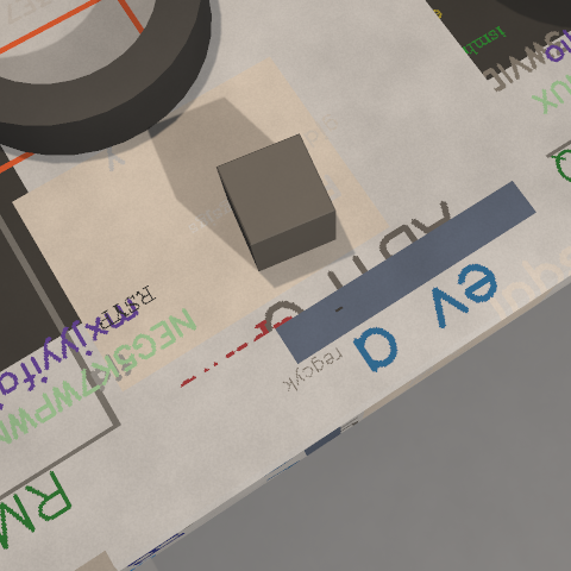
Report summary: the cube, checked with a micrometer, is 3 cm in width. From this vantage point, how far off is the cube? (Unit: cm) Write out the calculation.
Actual span = 3.0 cm (given)
Edges: (235, 219), (322, 183)
Span in pixels = √((322 − 235)² + (219 − 183)²) = 94 px
Focal length ≈ 840 px
Distance = focal length × actual span / span in pixels = 840 × 3.0 / 94 = 26.8 cm
